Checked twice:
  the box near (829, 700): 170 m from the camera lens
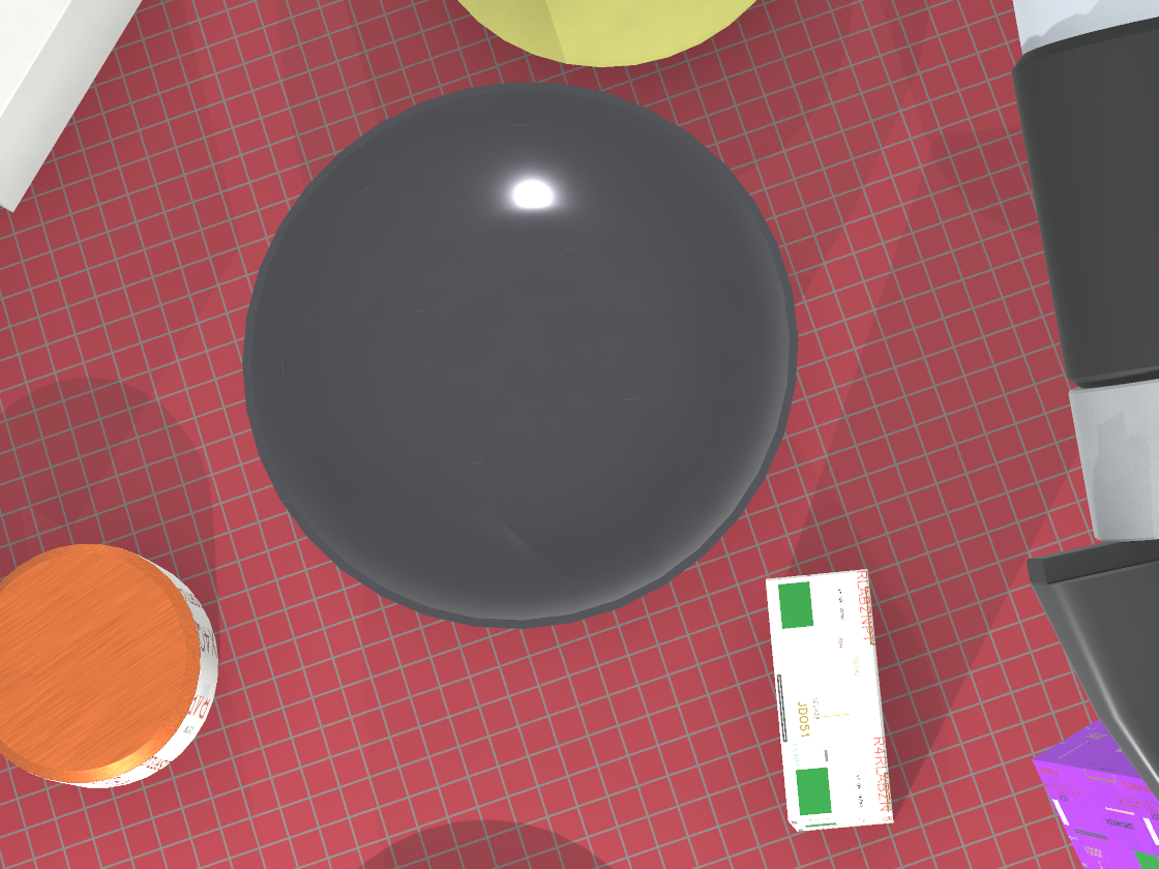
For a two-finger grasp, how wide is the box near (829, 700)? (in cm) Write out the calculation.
170 m can't be right, so I'll go by the picture.
Distance ≈ 91.9 cm
Opposite edges: (777, 705), (880, 695)
Apparent size = √((880 - 777)² + (705 - 695)²) = 103 px
Focal length ≈ 2790 px
Real size = distance · apparent size / focal length = 91.9 · 103 / 2790 = 3.4 cm
